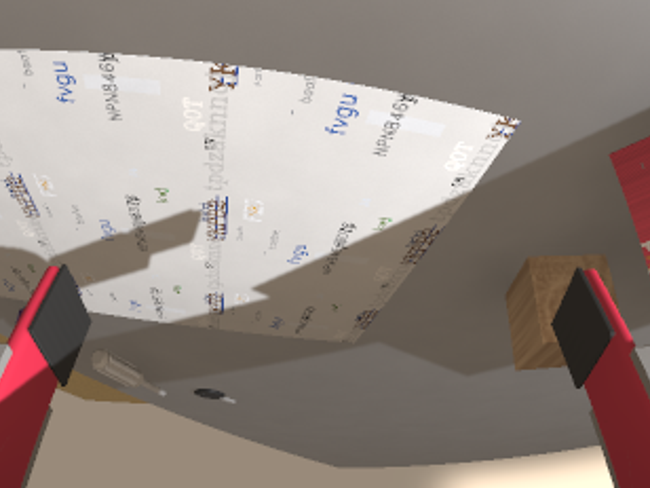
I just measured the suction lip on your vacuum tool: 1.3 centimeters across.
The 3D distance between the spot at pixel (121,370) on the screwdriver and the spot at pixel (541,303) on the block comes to 32.4 centimeters.
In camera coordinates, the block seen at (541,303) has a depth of 20.1 centimeters.
